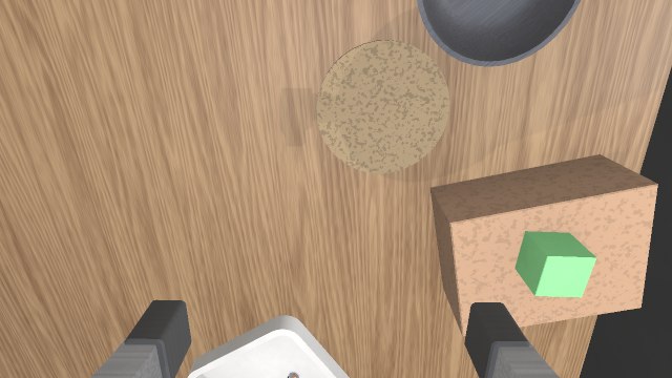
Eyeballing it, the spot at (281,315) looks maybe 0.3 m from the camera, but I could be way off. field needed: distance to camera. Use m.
0.334
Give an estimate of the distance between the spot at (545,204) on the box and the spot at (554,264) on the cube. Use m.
0.037
